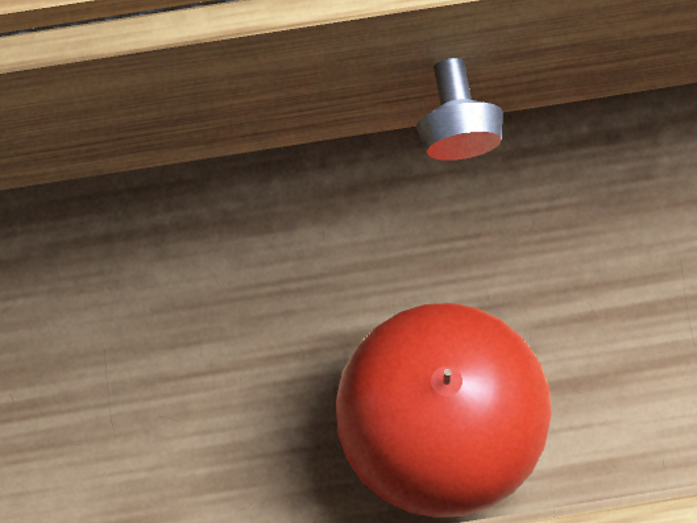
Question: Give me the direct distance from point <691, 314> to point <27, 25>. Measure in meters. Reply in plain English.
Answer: Somewhere around 0.32 m.

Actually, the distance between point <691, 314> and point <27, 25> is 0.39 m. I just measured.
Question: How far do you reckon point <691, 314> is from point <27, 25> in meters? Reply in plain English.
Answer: It comes to 0.39 m.

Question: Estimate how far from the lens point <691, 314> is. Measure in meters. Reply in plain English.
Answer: Depth: 1.8 m.

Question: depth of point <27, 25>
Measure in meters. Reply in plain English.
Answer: That's 1.54 m.

